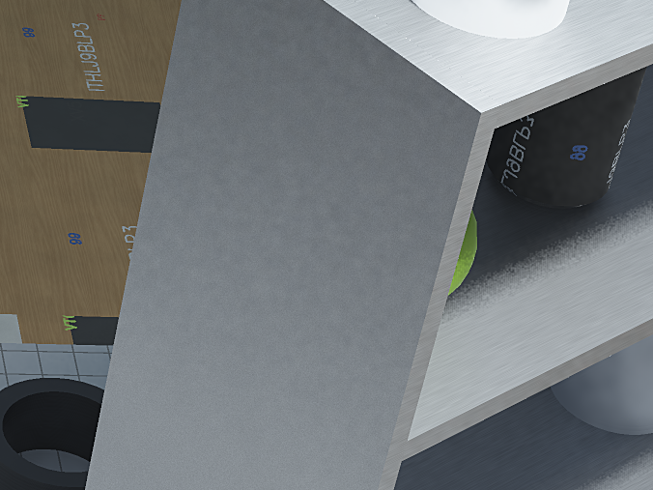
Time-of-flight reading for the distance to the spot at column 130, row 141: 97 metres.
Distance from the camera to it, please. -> I think there's been a mix-up: it looks like 3.3 metres, not 97 metres.
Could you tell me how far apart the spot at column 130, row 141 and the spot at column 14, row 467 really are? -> 1.5 metres
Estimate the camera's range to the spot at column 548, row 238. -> 1.5 metres
